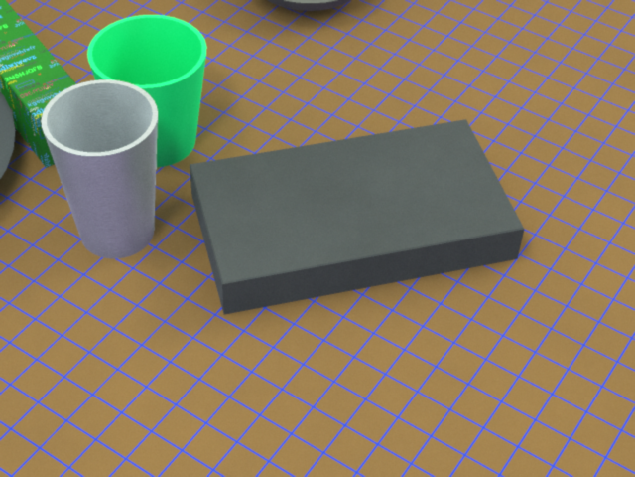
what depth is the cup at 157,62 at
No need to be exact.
80 cm
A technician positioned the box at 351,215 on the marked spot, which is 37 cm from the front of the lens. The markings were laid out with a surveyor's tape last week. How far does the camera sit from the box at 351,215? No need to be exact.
37 cm
